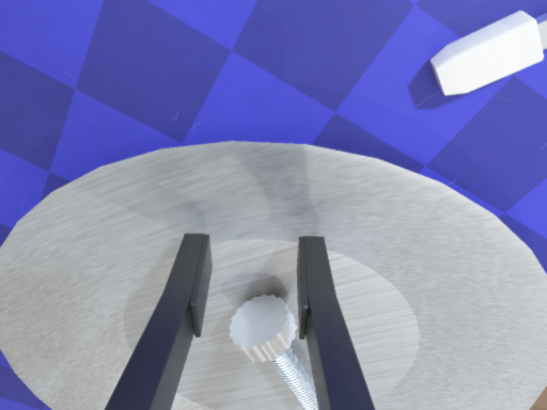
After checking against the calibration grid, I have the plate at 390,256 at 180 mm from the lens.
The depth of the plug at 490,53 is 126 mm.
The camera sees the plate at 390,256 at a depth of 180 mm.
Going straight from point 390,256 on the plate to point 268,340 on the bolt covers 61 mm.
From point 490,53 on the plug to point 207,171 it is 93 mm.
